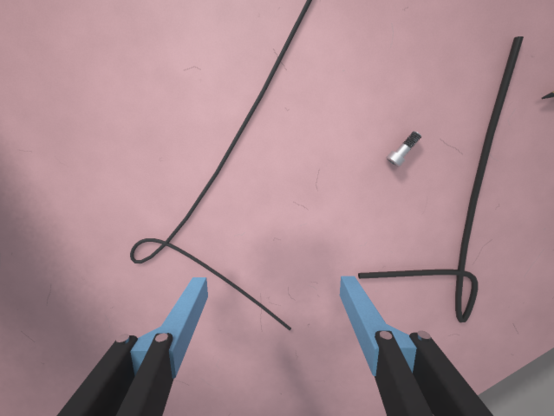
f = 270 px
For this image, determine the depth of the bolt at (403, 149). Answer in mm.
The depth is 200 mm.
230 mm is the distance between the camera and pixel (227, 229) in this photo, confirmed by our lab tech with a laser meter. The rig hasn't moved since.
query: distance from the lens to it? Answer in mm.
It's 230 mm away.
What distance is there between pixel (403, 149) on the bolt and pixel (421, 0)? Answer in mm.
It comes to 98 mm.
